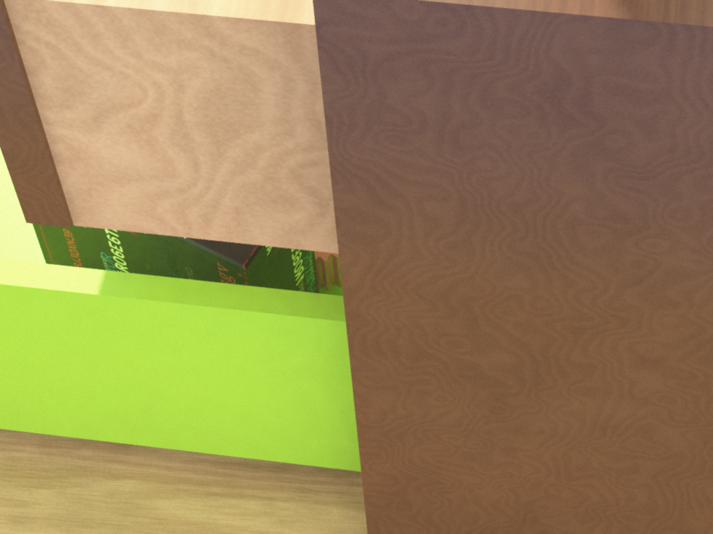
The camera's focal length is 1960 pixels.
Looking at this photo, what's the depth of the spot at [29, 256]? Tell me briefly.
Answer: It's roughly 657mm from the lens.
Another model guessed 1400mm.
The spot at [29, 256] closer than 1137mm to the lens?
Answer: Yes.
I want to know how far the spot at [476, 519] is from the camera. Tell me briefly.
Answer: 582mm or so.
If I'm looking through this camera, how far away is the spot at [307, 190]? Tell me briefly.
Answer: Around 480mm.
